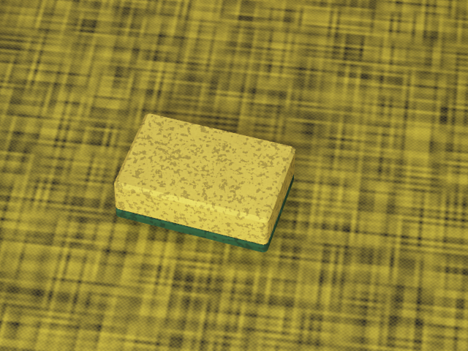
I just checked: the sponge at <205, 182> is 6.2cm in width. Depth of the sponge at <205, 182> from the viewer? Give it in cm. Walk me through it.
Actual size ≈ 6.2 cm (given)
Opposite edges: (191, 234), (217, 129)
Size in pixels = √((217 − 191)² + (234 − 129)²) = 108 px
Focal length ≈ 1780 px
Distance from the camera = focal length × actual size ÷ size in pixels = 1780 × 6.2 ÷ 108 = 102.2 cm
